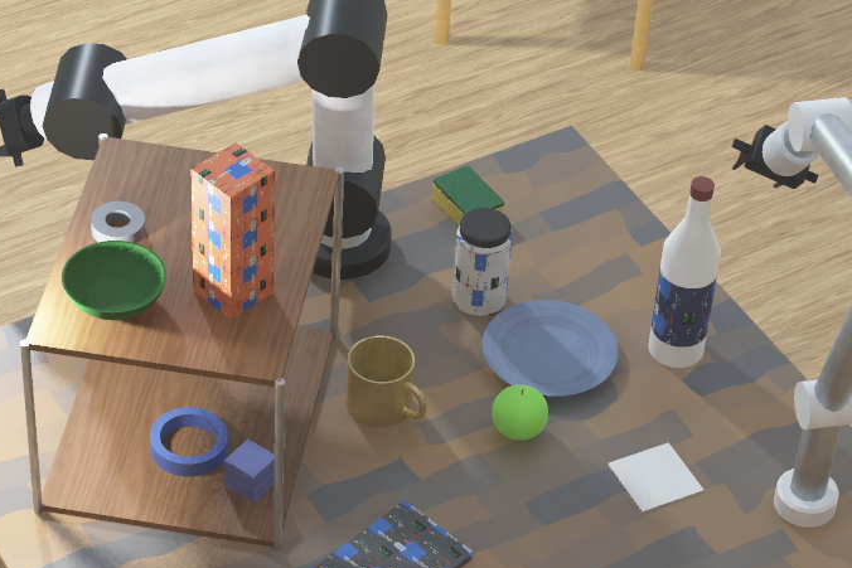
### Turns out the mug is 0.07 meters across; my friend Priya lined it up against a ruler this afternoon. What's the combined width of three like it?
Going by the figure you gave, it's 0.21 meters.

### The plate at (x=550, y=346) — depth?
2.83 meters.

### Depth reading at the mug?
It's 2.7 meters away.

